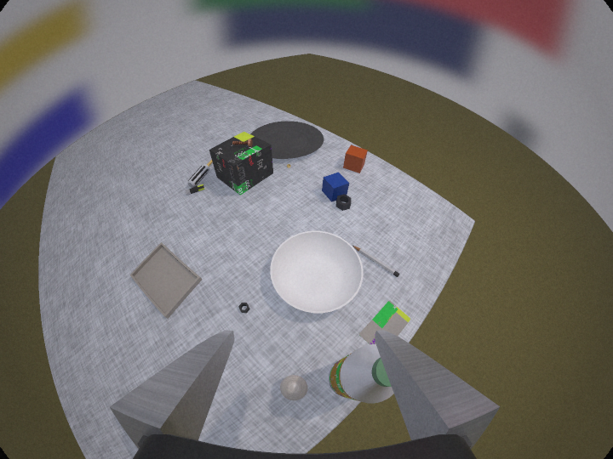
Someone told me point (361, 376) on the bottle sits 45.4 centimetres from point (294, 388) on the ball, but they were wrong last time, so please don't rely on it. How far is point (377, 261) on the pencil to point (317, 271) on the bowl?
11.7 centimetres
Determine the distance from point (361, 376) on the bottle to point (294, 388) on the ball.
12.9 centimetres
